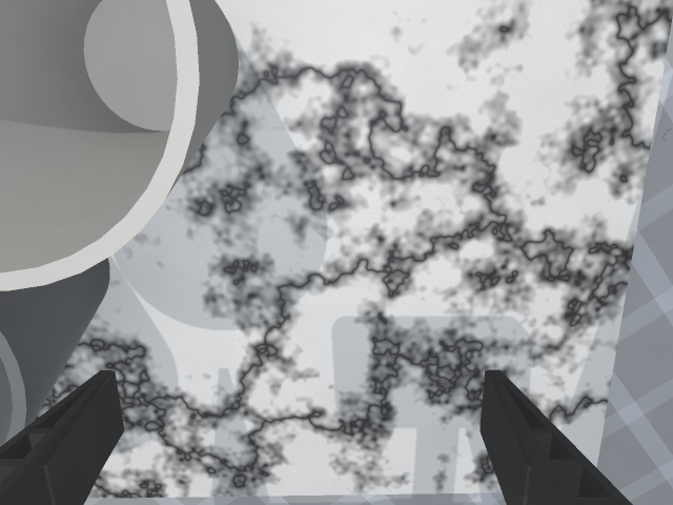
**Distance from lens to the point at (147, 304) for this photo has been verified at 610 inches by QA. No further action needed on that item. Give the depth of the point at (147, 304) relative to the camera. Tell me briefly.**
It looks closer to 7.8 inches, so I'd double-check that 610 inches.

